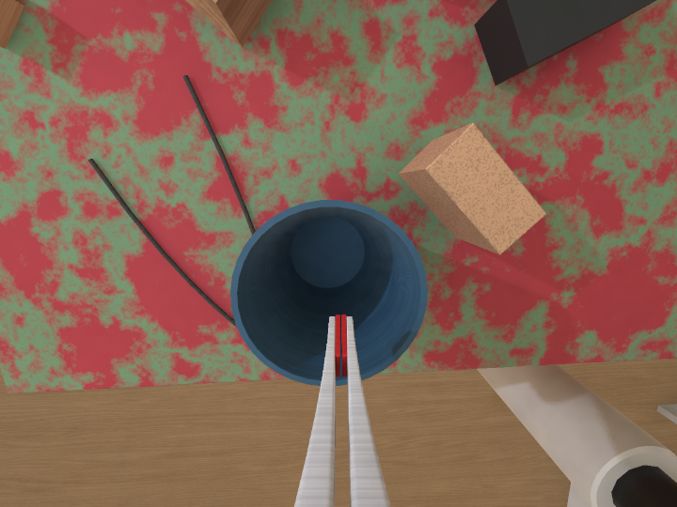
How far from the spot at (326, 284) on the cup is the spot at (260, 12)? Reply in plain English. Close to 194 millimetres.
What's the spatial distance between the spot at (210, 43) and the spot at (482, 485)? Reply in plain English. The distance is about 1929 millimetres.
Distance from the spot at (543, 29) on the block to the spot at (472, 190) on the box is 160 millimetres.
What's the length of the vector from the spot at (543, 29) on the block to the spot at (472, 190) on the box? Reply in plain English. It's 160 millimetres, as stated.
